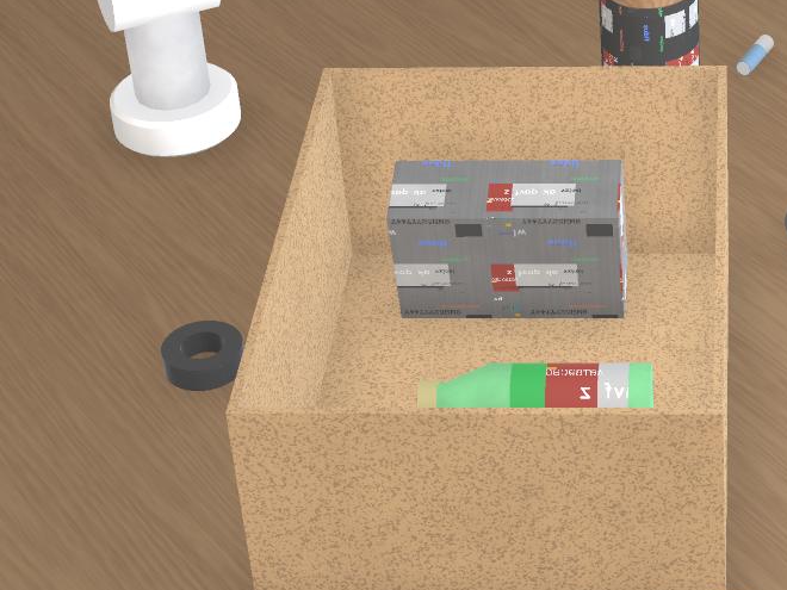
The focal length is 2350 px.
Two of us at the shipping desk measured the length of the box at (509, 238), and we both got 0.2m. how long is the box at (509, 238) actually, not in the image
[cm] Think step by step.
Actual span = 20.0 cm, as given
Answer: 20.0 cm
